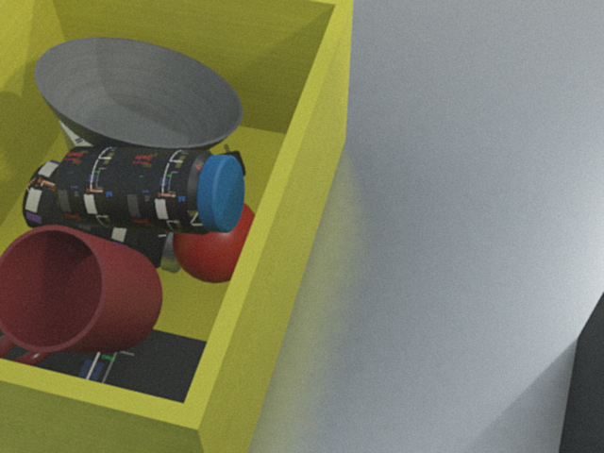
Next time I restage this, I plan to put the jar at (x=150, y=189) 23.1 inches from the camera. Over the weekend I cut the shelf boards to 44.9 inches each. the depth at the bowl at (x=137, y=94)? 27.6 inches.
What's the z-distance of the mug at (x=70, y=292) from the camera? 20.8 inches.
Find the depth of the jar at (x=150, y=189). 21 inches.
